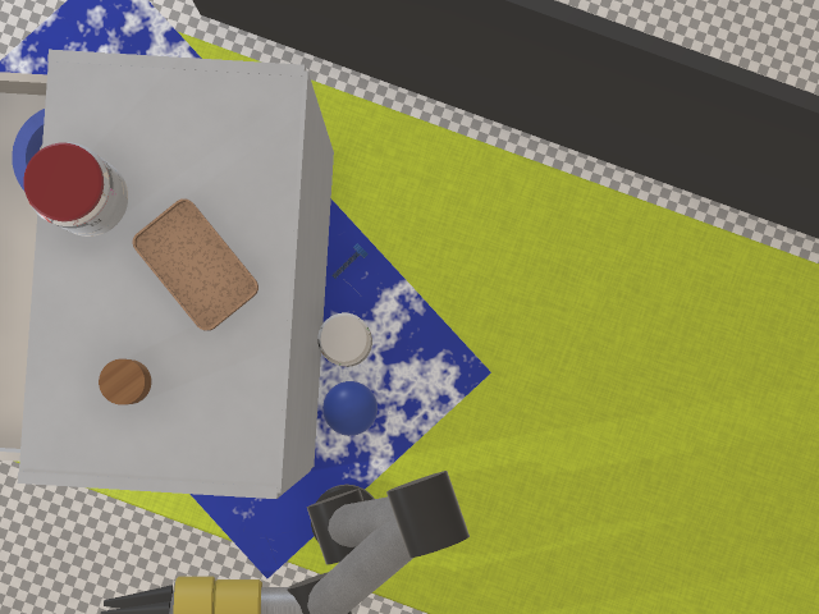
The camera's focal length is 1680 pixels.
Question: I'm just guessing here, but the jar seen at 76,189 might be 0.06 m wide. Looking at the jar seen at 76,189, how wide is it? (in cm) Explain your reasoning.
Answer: Depth ≈ 142.7 cm
Opposite edges: (57, 226), (94, 152)
Apparent size = √((94 - 57)² + (226 - 152)²) = 83 px
Physical size = depth × apparent size / focal length = 142.7 × 83 / 1680 = 7.1 cm
